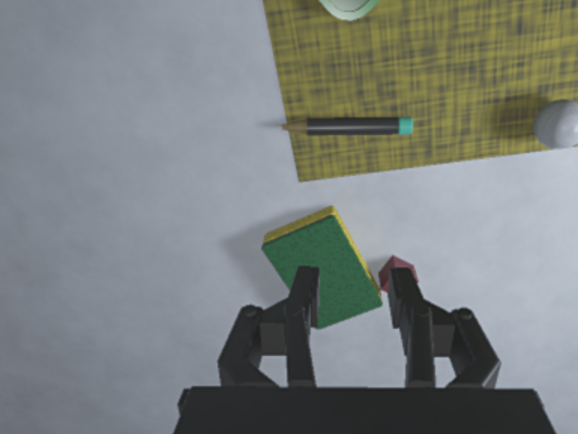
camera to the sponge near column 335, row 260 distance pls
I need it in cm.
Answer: About 37.8 centimeters from the camera.
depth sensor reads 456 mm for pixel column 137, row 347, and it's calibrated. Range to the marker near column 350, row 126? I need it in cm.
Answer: That's 30.1 centimeters.
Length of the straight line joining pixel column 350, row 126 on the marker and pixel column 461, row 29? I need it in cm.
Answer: I get 10.5 centimeters.
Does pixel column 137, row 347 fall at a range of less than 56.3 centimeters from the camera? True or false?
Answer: True
